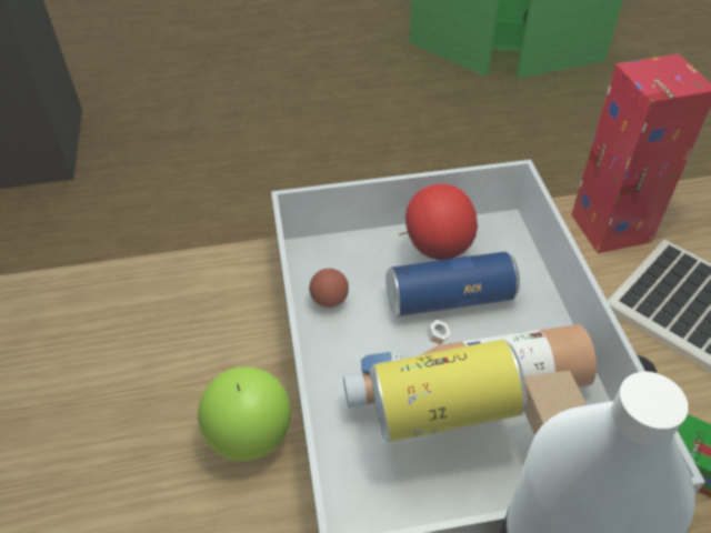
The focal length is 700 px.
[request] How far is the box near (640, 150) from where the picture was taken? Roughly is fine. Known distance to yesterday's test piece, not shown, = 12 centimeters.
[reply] 70 centimeters.
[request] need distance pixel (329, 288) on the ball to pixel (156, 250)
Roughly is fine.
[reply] 116 centimeters.
